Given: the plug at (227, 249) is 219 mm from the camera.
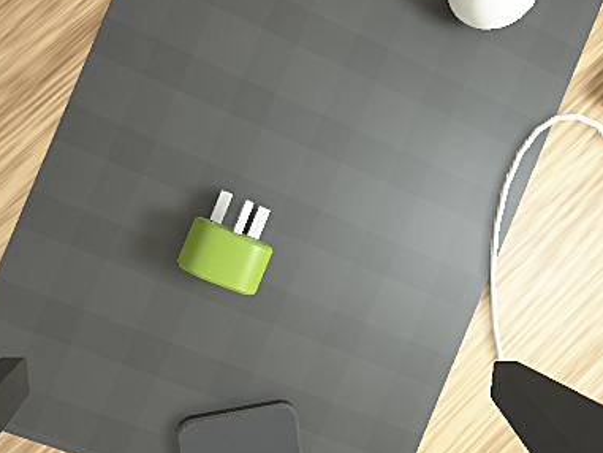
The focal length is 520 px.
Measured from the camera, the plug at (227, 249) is 219 mm away.
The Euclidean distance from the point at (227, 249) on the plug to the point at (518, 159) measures 156 mm.
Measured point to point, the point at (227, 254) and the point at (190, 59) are 93 mm apart.
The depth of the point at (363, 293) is 264 mm.
